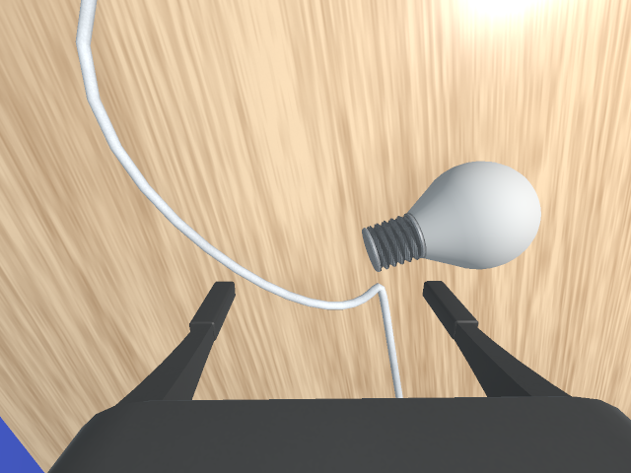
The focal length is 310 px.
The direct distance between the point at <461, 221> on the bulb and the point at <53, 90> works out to 20.6 cm.
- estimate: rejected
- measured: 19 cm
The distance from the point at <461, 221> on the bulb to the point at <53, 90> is 19 cm.
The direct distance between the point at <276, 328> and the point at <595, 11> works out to 23.6 cm.
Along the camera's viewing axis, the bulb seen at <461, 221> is 13 cm out.
